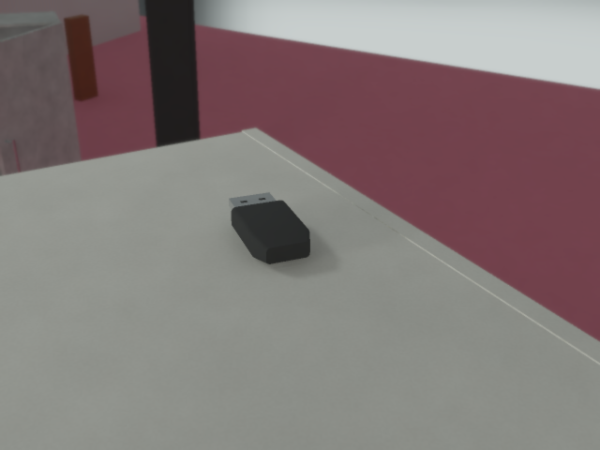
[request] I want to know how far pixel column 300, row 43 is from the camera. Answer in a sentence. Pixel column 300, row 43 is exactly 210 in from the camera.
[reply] Pixel column 300, row 43 has a depth from the camera of 210 in.
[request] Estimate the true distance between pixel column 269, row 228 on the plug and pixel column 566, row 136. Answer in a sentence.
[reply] The Euclidean distance from pixel column 269, row 228 on the plug to pixel column 566, row 136 measures 145.5 in.
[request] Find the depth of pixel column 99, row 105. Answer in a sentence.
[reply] The distance from the camera to pixel column 99, row 105 is 150.8 in.
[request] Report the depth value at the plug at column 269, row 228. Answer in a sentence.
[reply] The range from the camera to the plug at column 269, row 228 is 7.7 in.
